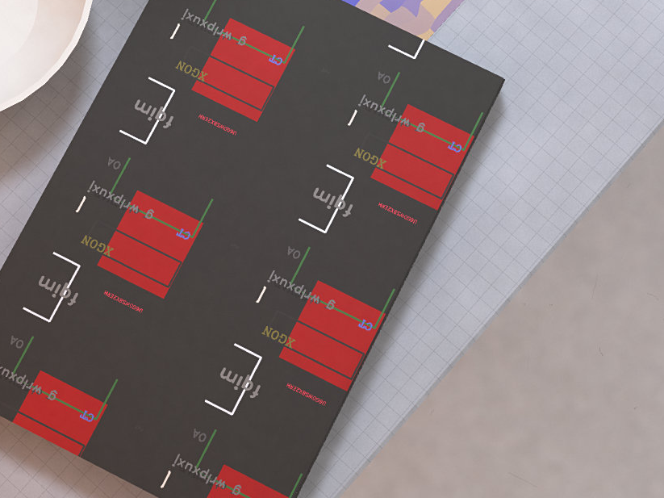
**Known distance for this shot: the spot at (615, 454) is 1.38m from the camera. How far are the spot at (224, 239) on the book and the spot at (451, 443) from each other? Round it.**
Straight line: 0.81m.

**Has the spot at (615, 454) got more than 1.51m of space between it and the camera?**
no

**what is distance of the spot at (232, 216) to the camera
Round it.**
The depth is 0.61m.

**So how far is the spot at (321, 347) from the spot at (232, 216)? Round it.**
Straight line: 0.06m.

